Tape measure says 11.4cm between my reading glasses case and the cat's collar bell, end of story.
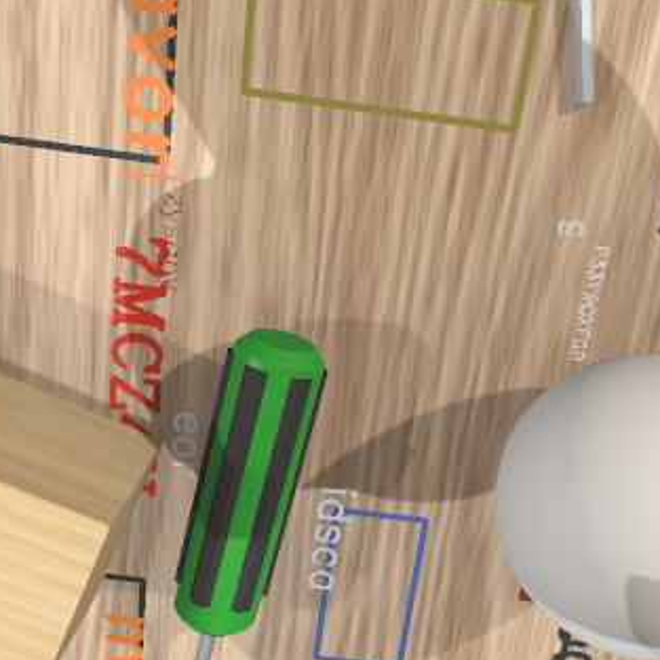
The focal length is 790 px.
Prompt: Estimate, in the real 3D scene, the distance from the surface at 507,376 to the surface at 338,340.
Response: 4.2cm.

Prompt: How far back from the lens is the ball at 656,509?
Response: 13.3cm.

